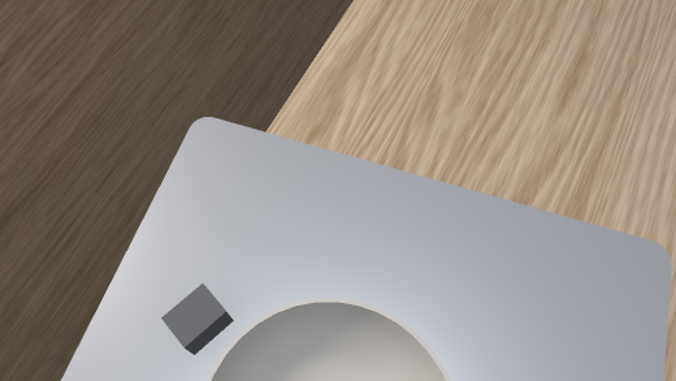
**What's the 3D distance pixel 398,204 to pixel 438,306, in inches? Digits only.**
3.5

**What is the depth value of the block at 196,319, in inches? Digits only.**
15.9

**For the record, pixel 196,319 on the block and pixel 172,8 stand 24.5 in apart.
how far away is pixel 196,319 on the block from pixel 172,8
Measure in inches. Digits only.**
24.5

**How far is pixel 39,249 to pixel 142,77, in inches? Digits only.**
11.9

